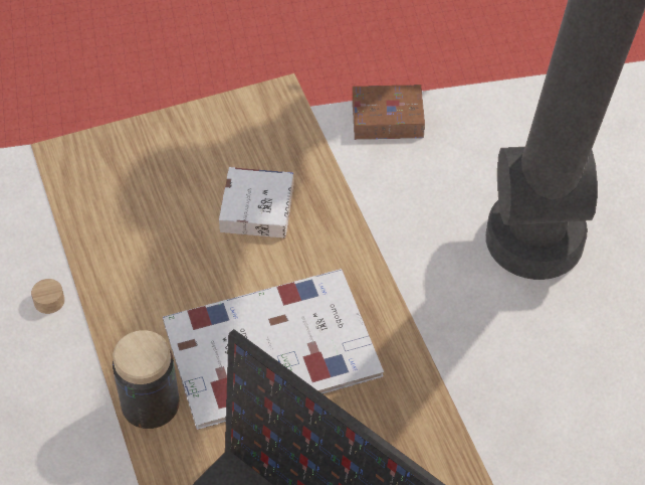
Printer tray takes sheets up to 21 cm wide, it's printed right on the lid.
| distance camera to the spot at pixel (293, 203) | 177 cm |
